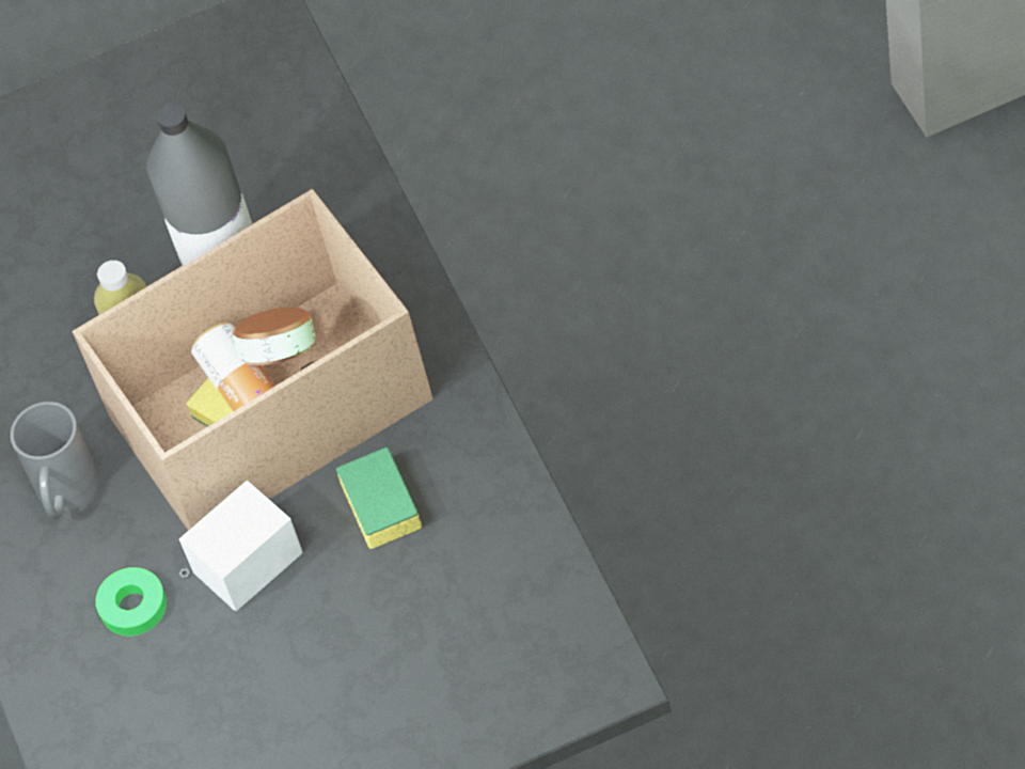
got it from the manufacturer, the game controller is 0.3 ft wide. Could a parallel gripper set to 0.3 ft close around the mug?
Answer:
Yes
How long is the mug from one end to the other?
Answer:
0.4 ft
